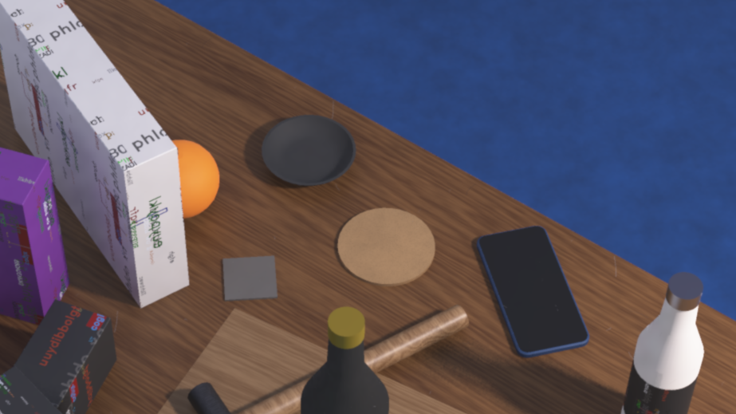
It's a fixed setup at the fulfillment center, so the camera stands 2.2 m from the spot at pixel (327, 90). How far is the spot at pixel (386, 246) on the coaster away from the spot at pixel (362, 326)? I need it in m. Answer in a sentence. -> A straight line from the spot at pixel (386, 246) on the coaster to the spot at pixel (362, 326) would be 0.31 m long.
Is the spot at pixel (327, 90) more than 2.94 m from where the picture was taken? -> no
